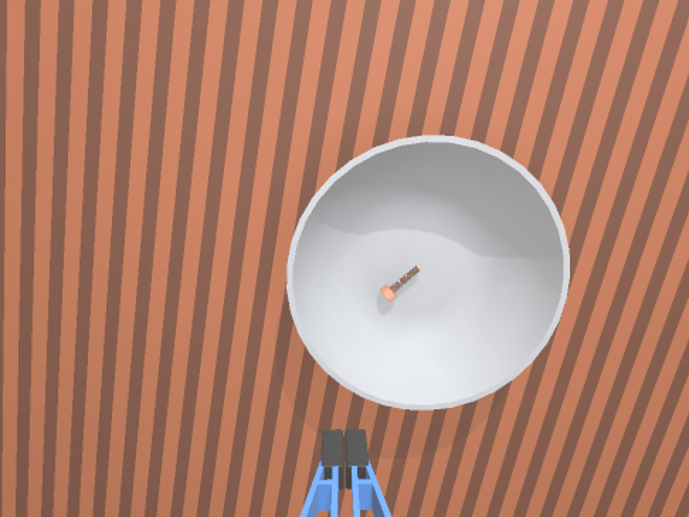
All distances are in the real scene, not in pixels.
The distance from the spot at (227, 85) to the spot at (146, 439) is 22.4 centimetres.
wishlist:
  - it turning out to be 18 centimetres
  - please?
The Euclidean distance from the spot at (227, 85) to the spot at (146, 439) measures 22.4 centimetres.
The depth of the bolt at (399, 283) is 20.7 centimetres.
